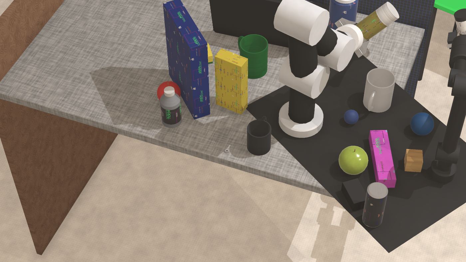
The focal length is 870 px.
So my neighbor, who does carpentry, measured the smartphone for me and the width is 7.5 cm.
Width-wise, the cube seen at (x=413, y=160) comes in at 5 cm.
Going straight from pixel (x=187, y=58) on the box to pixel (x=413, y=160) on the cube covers 68 cm.
